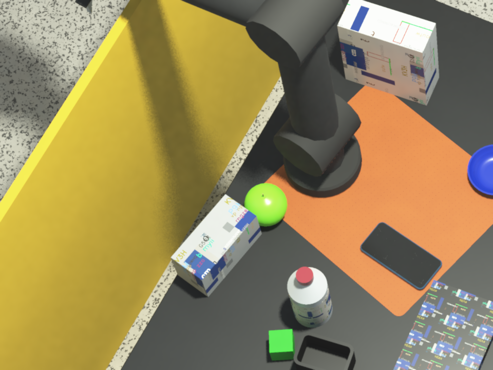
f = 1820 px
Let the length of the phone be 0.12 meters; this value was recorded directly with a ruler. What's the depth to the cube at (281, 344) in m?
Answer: 2.73
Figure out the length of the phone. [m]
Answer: 0.12
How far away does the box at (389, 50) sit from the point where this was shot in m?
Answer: 2.8
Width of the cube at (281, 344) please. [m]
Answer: 0.04
